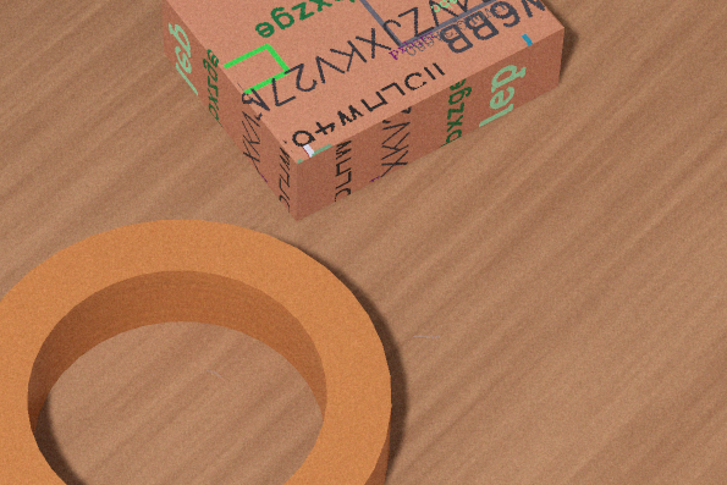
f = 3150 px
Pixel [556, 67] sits 88.2 centimetres from the camera.
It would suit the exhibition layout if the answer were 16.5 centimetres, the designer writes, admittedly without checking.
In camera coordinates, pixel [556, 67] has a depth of 88.2 centimetres.
